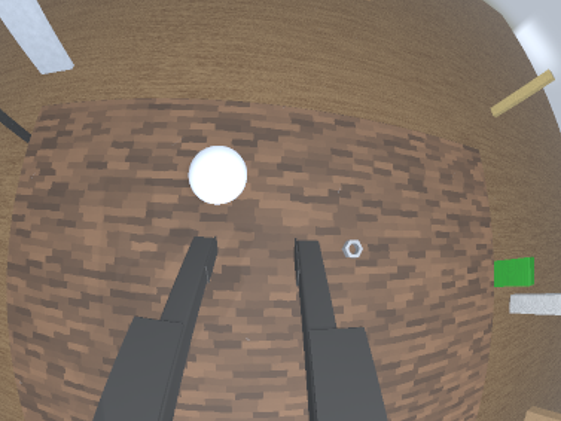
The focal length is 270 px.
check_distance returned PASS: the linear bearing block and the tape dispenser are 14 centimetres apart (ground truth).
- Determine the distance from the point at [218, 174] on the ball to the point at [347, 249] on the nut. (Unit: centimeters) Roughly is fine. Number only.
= 16
